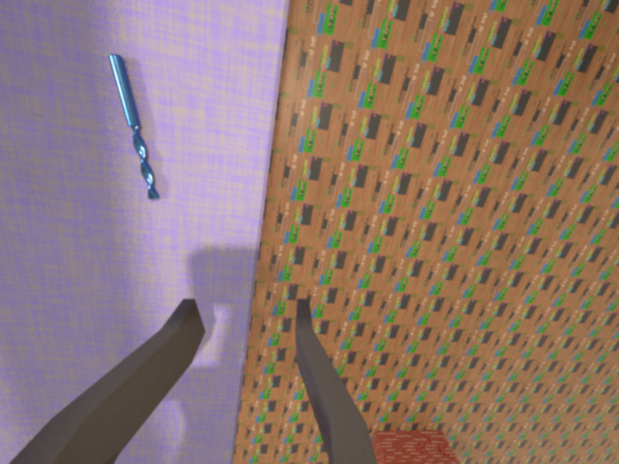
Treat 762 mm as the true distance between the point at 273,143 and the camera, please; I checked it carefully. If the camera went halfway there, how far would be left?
381 mm

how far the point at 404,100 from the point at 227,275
812 mm

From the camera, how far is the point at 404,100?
762 mm

